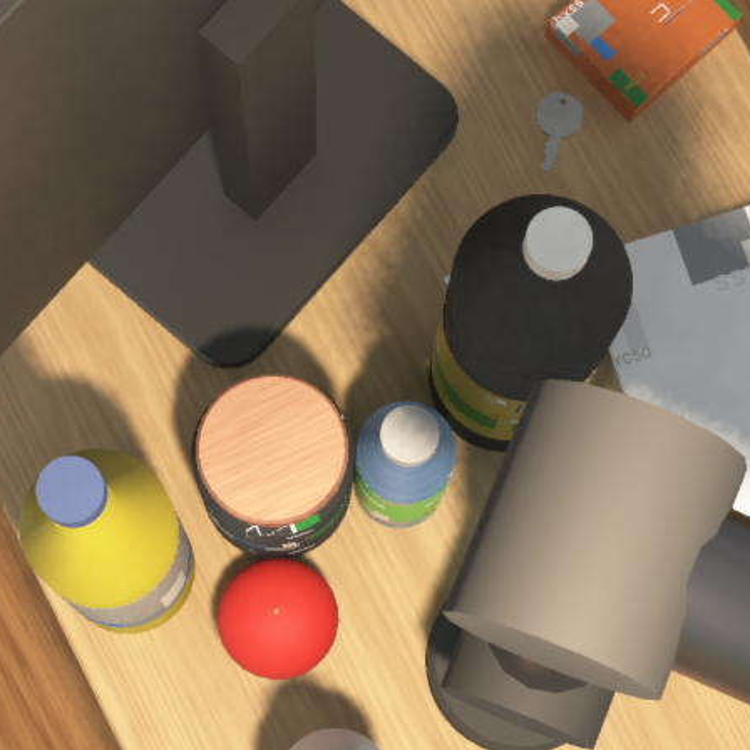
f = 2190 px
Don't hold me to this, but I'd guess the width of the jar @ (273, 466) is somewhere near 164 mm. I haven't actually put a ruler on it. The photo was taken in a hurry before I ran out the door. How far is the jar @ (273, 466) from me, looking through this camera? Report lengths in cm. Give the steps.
Real size: about 8.3 cm
Edge pixels: (193, 465), (352, 465)
Apparent size = 352 - 193 = 159 px
Distance = focal length * real size / apparent size = 2190 * 8.3 / 159 = 114.3 cm
